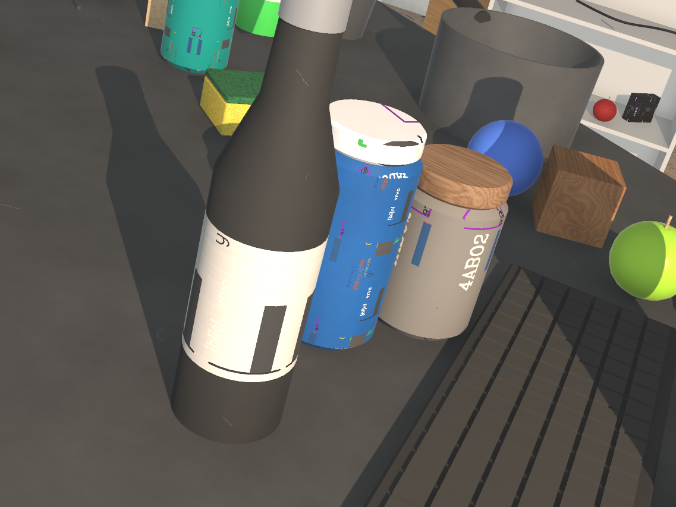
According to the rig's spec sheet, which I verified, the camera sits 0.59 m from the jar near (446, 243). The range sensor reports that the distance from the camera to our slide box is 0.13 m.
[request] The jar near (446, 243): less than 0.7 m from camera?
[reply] yep
